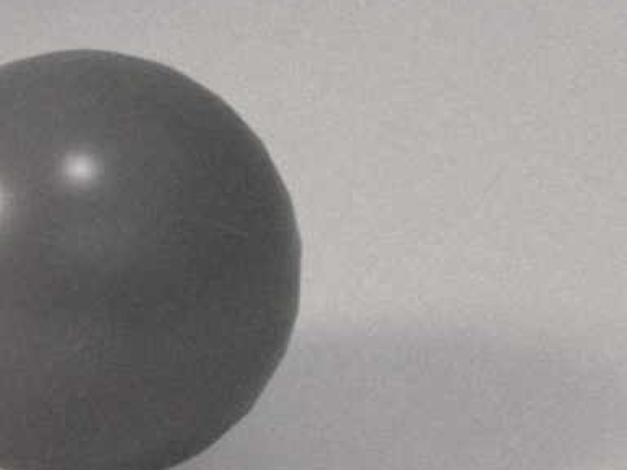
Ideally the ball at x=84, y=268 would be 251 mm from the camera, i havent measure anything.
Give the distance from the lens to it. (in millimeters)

409 mm from the camera.

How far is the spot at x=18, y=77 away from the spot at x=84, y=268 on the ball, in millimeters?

Around 35 mm, point to point.

